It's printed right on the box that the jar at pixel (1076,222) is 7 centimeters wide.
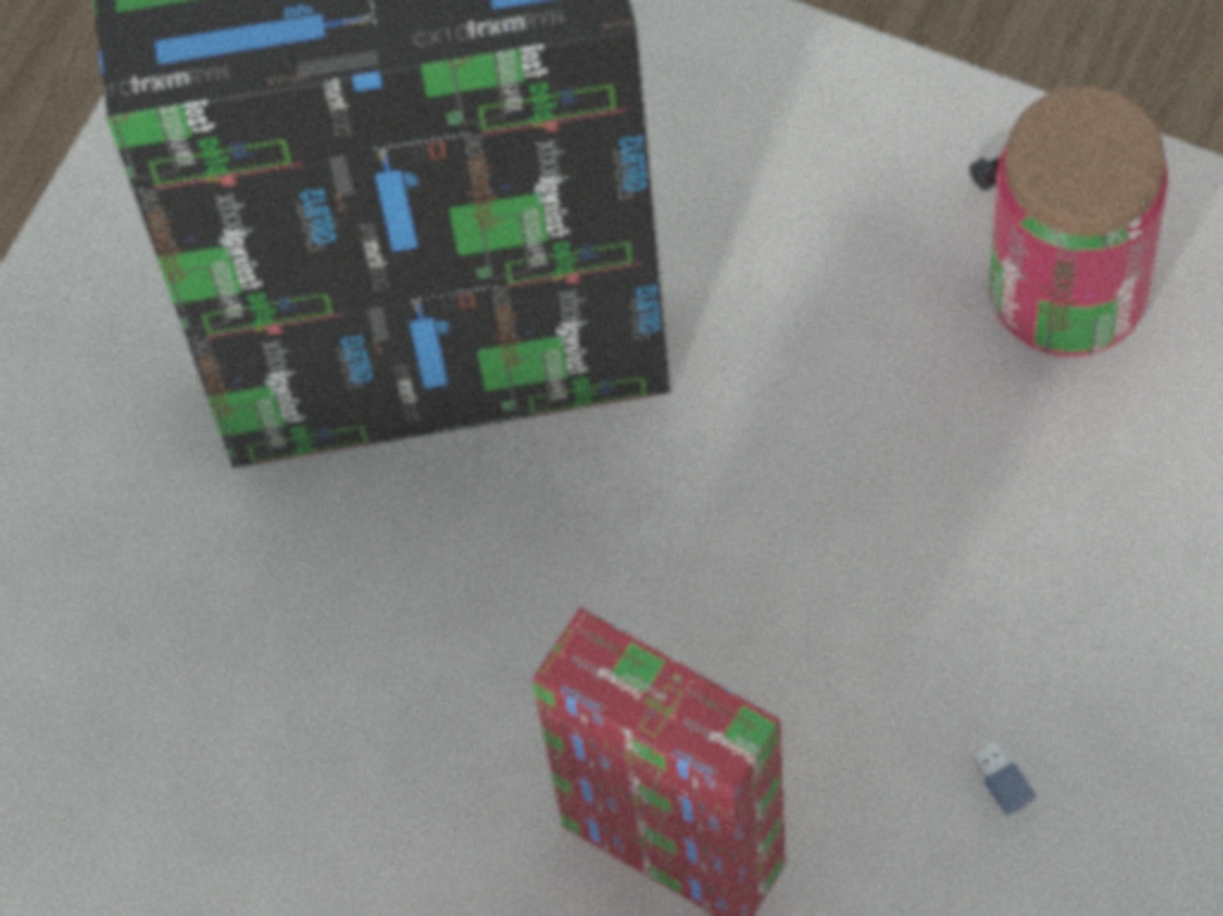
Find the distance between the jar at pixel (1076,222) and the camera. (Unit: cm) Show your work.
Physical size ≈ 7.0 cm (as stated)
Opposite edges: (996, 214), (1159, 228)
Size in the image = √((1159 - 996)² + (228 - 214)²) = 164 px
Focal length ≈ 3540 px
Depth = focal length × physical size / size in the image = 3540 × 7.0 / 164 = 151.1 cm
